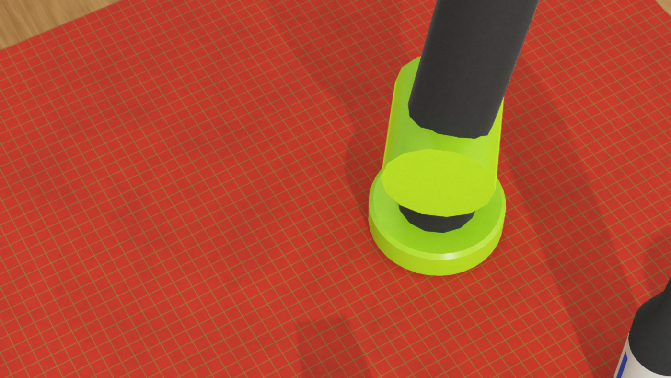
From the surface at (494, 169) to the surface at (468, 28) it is 6.7 inches.
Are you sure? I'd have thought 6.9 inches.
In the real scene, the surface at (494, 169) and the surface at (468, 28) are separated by 6.7 inches, point to point.
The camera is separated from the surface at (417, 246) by 49 inches.
